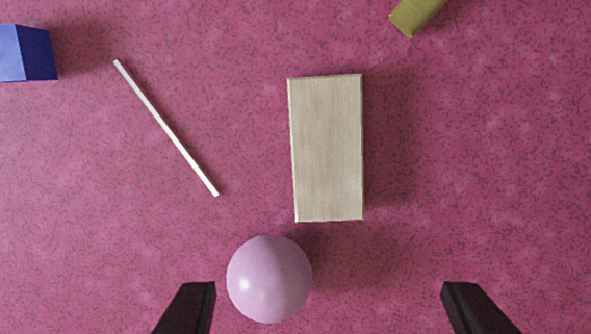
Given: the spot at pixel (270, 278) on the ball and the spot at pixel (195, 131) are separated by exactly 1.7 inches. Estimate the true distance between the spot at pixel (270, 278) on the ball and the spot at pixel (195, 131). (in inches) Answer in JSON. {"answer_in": 1.7}
